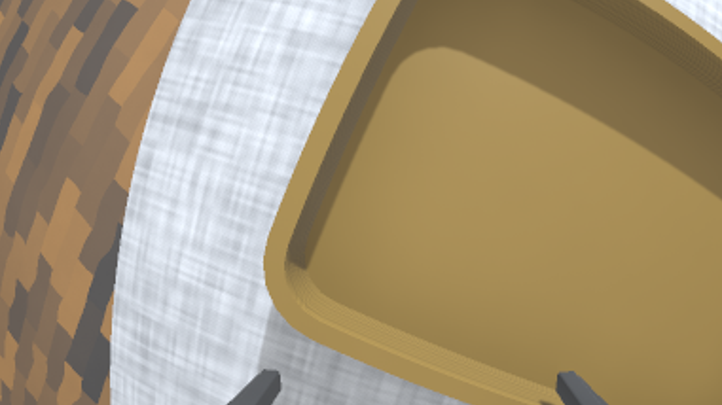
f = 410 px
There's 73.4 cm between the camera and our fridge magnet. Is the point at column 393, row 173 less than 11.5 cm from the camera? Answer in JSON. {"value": false}
